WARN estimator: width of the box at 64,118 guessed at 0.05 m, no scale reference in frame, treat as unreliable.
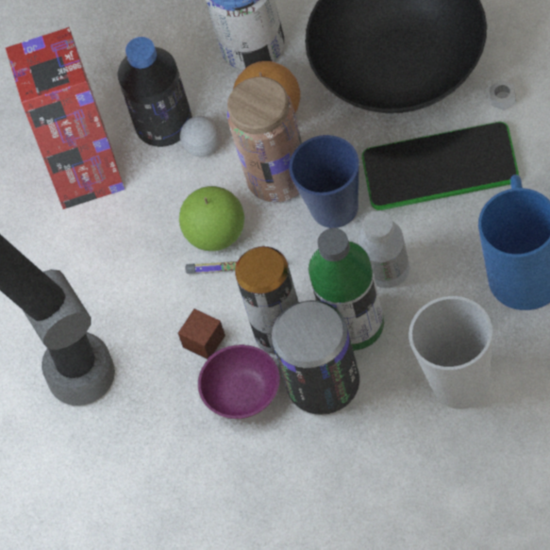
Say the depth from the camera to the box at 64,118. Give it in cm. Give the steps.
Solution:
Actual size ~ 6.9 cm
Edges: (32, 130), (97, 107)
Size in pixels = sqrt((97 - 32)**2 + (130 - 107)**2) = 69 px
Focal length ~ 3370 px
Distance from the camera = focal length * actual size / size in pixels = 3370 * 6.9 / 69 = 337.0 cm
